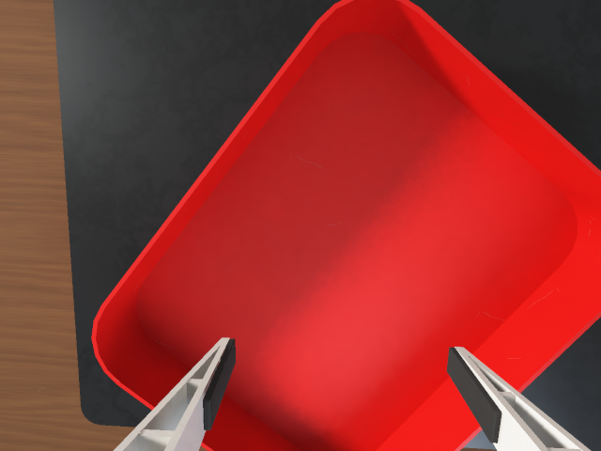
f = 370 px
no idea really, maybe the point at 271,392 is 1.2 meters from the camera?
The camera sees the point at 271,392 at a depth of 0.248 meters.
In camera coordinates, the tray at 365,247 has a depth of 0.229 meters.
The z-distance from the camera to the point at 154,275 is 0.236 meters.
